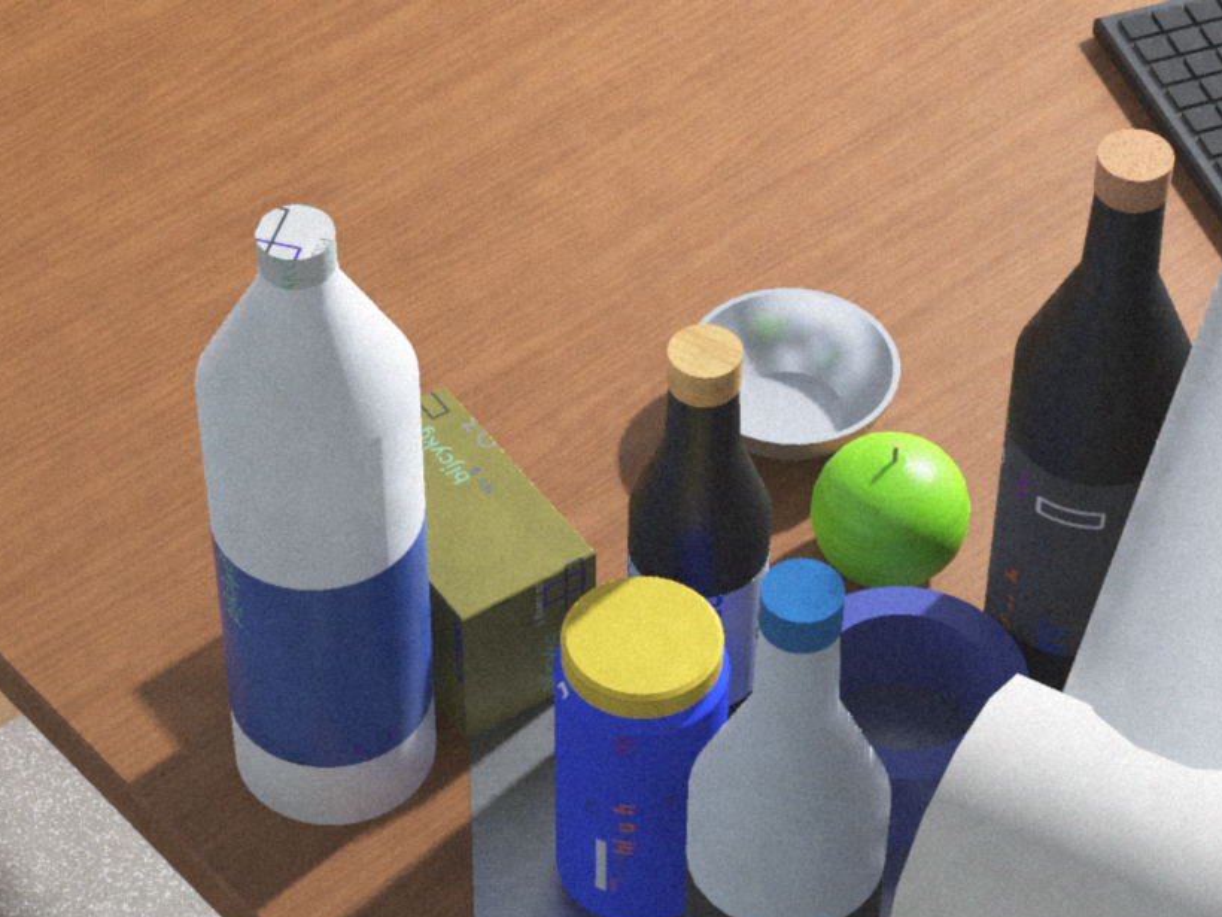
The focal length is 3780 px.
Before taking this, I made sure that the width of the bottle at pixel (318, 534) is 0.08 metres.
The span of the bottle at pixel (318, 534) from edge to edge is 0.08 metres.
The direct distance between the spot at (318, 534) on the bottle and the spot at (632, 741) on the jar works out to 0.14 metres.
